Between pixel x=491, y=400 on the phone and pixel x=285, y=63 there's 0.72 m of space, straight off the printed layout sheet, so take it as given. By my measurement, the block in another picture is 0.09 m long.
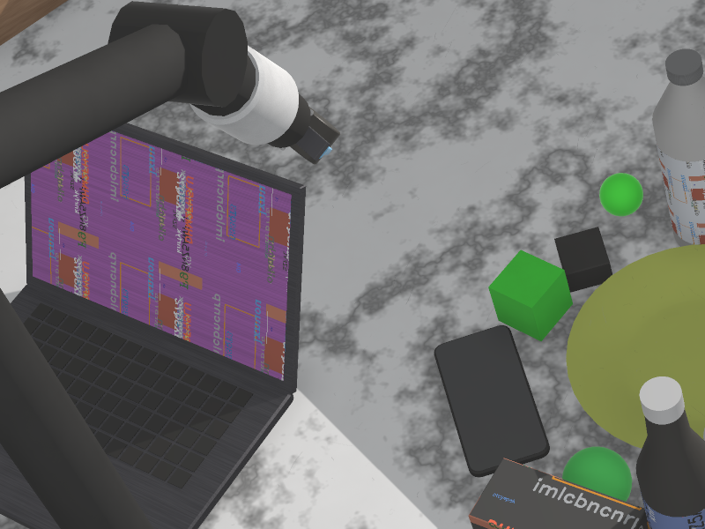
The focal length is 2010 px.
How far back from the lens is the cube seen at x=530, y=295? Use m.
It's 2.45 m away.

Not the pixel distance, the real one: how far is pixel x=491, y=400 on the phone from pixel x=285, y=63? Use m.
The answer is 0.72 m.

